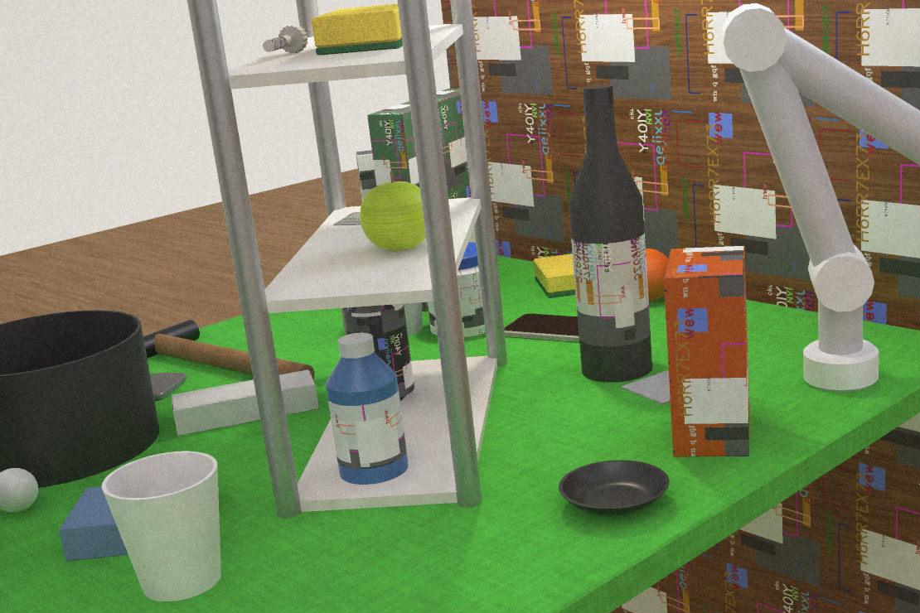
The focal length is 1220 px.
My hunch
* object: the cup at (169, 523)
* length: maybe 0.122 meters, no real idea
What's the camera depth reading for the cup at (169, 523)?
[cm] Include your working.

Real size ~ 11.6 cm
Endpoints: (151, 455), (205, 591)
Size in the image = sqrt((205 - 151)**2 + (591 - 455)**2) = 146 px
Depth = focal length * real size / size in the image = 1220 * 11.6 / 146 = 96.9 cm
